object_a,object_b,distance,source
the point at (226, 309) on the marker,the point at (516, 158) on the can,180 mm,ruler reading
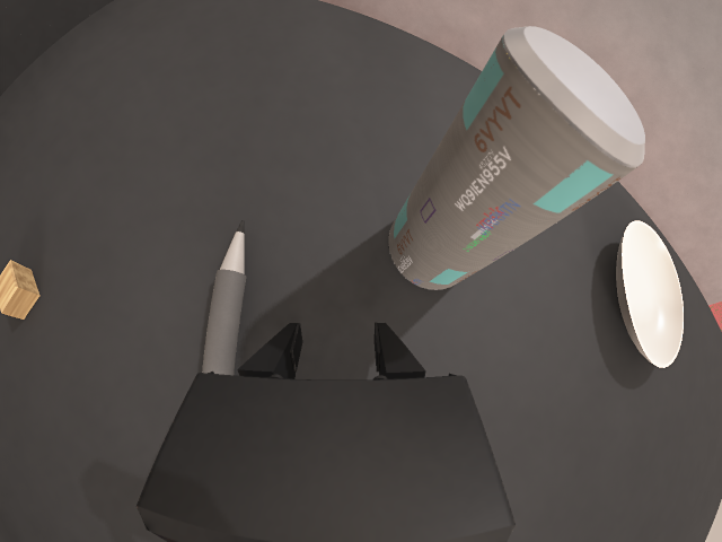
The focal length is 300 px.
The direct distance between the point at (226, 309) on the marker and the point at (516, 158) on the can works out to 180 mm.
